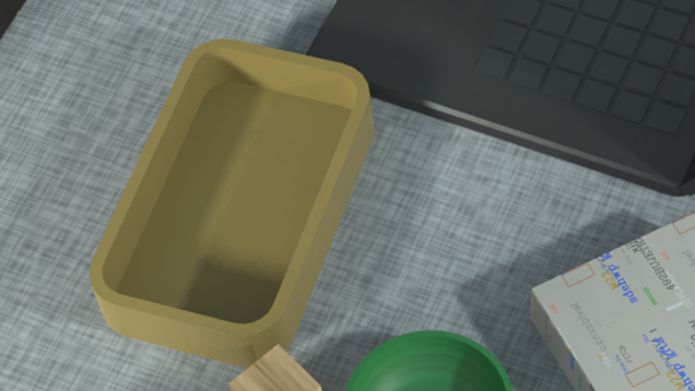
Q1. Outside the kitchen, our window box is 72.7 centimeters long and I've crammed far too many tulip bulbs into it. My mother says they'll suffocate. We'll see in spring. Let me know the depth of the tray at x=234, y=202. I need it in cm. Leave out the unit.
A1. 103.4

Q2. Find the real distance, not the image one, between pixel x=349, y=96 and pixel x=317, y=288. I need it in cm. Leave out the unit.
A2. 10.9

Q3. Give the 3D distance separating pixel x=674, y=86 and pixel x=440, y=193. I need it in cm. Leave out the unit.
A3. 13.3

